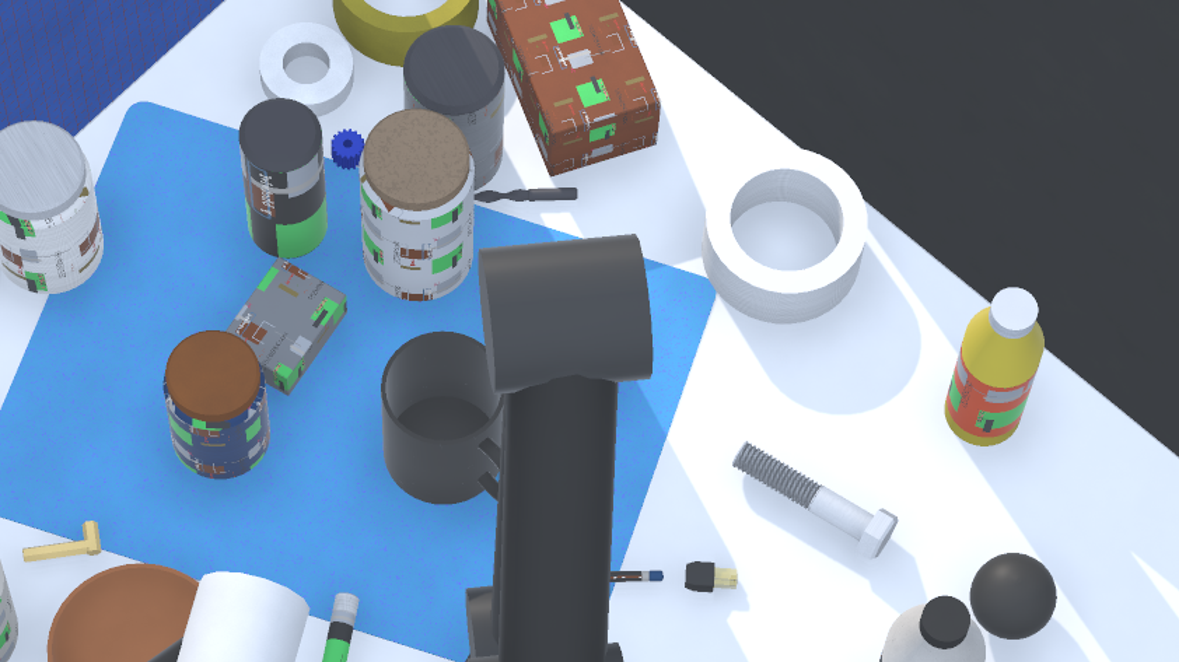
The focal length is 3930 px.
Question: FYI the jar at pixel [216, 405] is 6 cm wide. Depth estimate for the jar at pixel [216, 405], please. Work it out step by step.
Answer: Actual span ≈ 6.0 cm (from the question)
Endpoints: (167, 410), (266, 399)
Apparent span = √((266 - 167)² + (410 - 399)²) = 100 px
Depth = focal length × actual span / apparent span = 3930 × 6.0 / 100 = 235.8 cm
